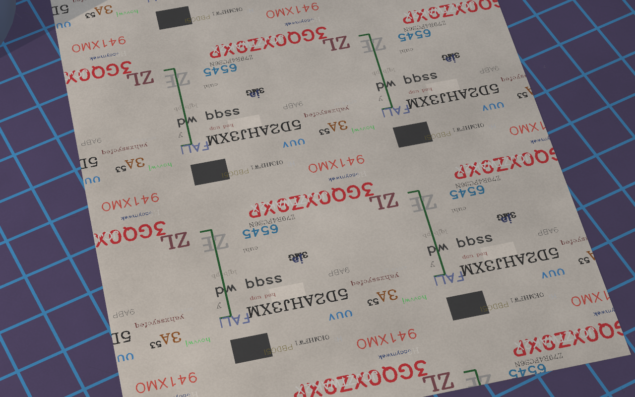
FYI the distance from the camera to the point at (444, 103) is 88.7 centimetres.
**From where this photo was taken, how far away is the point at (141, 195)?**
About 85.6 centimetres

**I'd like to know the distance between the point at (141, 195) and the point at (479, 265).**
About 16.6 centimetres

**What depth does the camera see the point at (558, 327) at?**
About 81.1 centimetres

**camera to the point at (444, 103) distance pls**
88.7 centimetres

